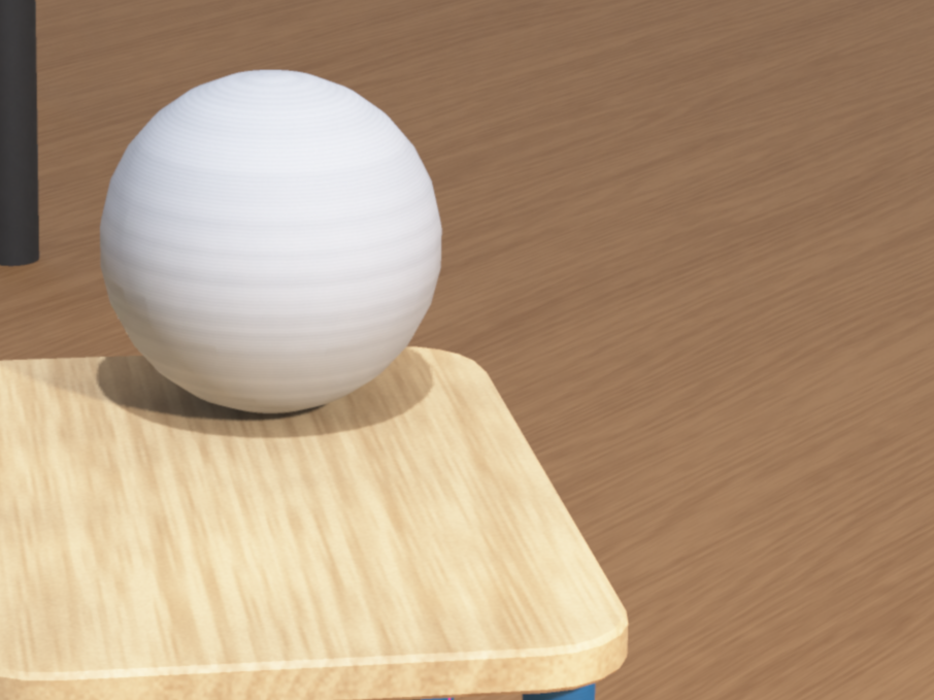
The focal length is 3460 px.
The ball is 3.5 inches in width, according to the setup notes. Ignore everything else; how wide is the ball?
3.5 inches
